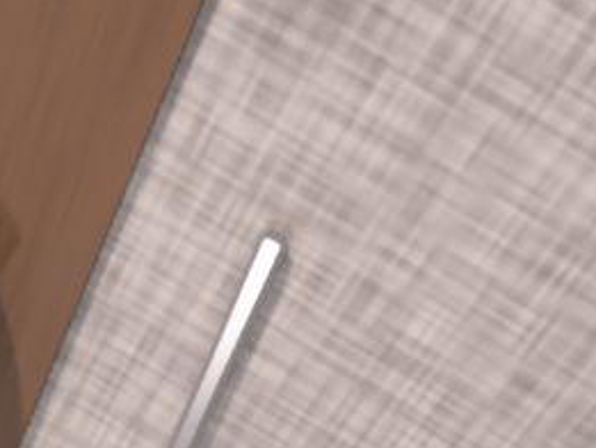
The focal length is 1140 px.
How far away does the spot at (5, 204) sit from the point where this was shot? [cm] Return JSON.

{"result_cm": 21.7}

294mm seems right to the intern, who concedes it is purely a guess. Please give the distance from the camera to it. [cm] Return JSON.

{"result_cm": 21.7}

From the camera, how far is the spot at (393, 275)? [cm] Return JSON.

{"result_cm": 20.8}

